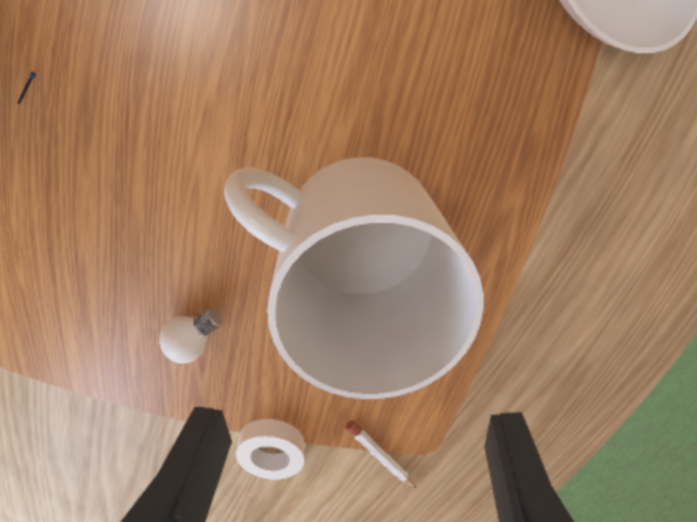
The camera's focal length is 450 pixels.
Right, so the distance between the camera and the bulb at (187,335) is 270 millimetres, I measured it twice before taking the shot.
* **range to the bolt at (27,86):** 218 millimetres
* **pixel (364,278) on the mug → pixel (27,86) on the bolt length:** 248 millimetres
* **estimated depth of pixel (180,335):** 269 millimetres
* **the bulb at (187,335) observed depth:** 270 millimetres
